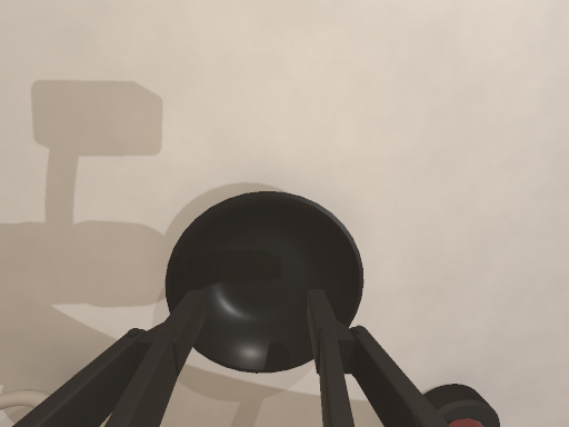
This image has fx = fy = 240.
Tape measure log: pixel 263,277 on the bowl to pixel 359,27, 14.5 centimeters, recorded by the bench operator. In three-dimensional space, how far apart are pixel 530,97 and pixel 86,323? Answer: about 29.2 centimeters
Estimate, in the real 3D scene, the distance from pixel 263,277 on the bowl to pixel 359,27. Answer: 14.5 centimeters
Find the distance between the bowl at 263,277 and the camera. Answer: about 14.3 centimeters
